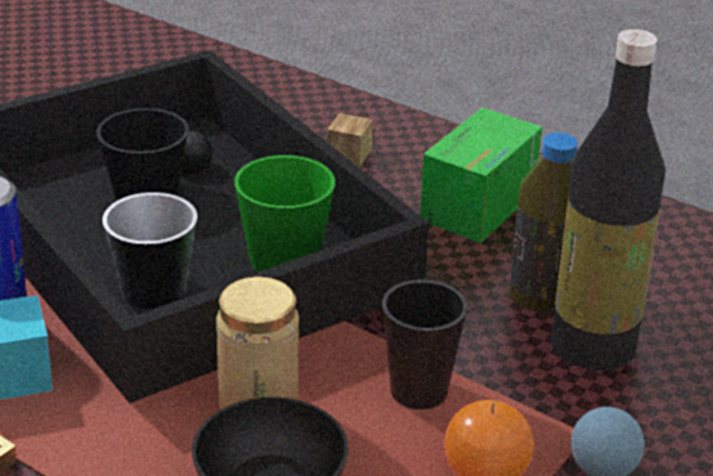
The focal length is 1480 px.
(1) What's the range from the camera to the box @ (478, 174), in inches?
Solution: about 55 inches
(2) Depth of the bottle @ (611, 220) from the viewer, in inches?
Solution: about 46.9 inches
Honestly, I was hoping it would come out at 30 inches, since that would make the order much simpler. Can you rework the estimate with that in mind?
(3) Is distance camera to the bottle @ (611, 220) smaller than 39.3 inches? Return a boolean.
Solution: false
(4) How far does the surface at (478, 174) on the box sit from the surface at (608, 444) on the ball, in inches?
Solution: about 14 inches
